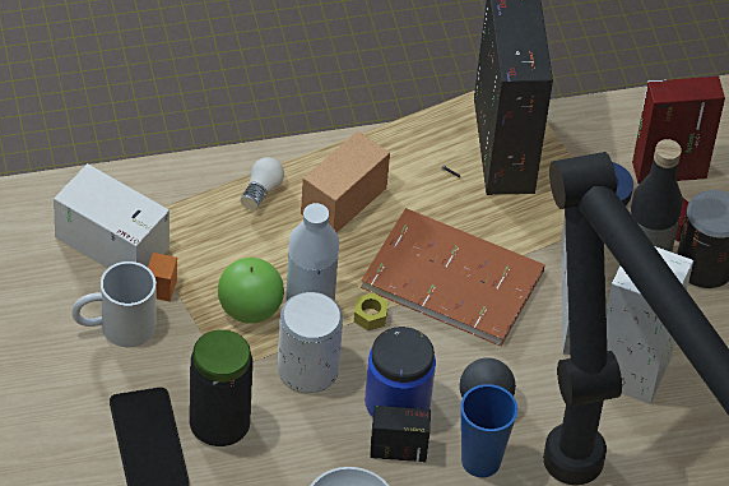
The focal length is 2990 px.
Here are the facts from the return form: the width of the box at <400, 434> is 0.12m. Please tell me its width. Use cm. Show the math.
Real size ~ 12.0 cm (your figure)
So the width is 12.0 cm.
